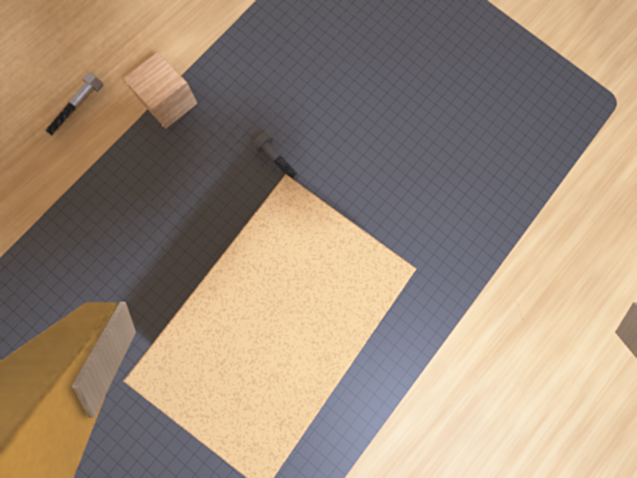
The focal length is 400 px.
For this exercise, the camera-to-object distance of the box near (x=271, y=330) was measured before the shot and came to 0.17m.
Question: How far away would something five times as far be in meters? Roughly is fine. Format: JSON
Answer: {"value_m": 0.85}

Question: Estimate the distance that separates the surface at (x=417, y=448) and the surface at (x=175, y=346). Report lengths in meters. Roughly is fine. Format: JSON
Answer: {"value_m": 0.15}

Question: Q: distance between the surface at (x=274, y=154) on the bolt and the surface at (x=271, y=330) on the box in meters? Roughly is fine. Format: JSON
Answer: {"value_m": 0.11}

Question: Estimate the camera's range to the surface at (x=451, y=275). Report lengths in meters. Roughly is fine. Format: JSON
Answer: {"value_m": 0.24}

